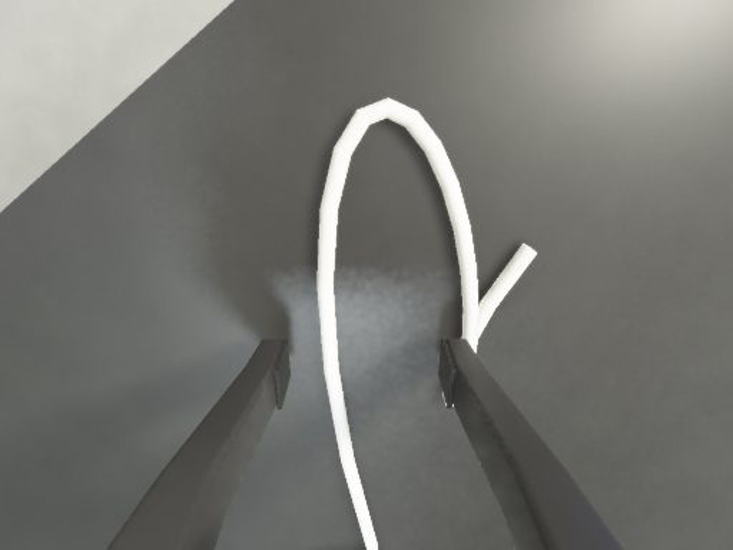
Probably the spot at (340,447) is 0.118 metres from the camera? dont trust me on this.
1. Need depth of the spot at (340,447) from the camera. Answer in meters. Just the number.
0.178
